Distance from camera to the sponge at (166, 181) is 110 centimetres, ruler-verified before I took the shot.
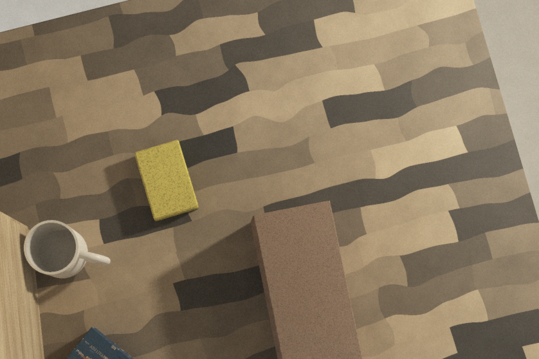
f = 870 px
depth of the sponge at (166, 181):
110 centimetres
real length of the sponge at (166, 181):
9 centimetres
